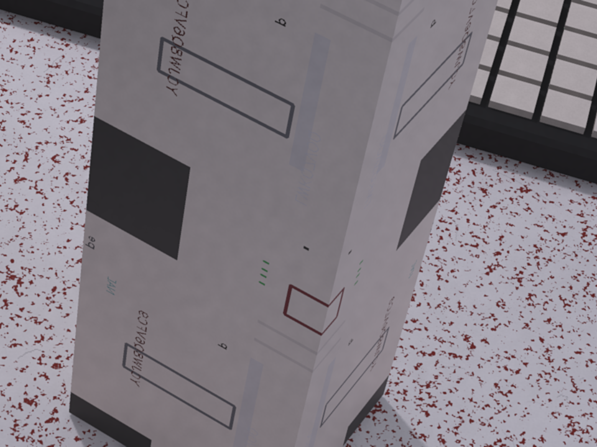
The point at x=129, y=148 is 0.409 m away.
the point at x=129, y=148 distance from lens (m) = 0.409
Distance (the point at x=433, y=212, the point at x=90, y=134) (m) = 0.166
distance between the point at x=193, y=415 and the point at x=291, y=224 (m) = 0.087
